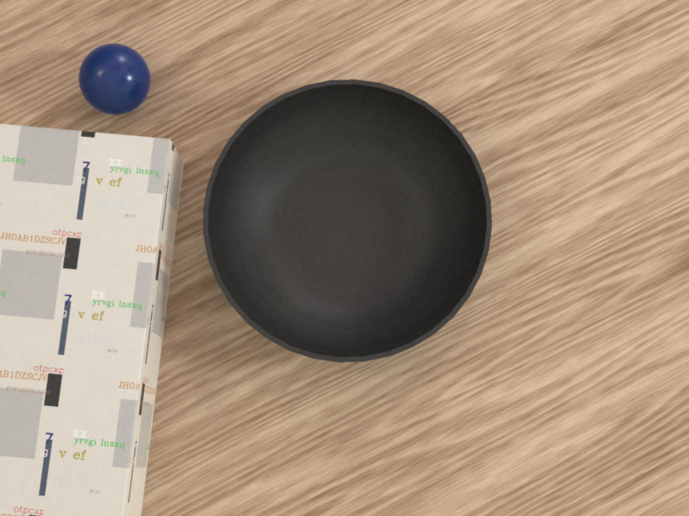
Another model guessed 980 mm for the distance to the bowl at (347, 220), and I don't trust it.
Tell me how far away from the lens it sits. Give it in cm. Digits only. 71.8
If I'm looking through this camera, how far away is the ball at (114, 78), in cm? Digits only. 69.4
